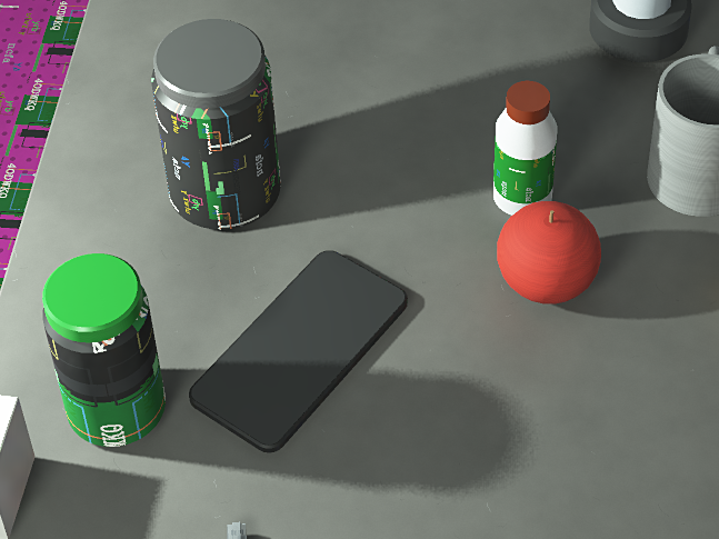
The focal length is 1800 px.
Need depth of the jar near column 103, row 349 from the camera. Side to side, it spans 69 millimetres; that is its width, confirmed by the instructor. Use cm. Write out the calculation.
Real size ≈ 6.9 cm (from the question)
Edge pixels: (53, 362), (153, 337)
Size in pixels = √((153 - 53)² + (362 - 337)²) = 103 px
Depth = focal length × real size / size in pixels = 1800 × 6.9 / 103 = 120.6 cm
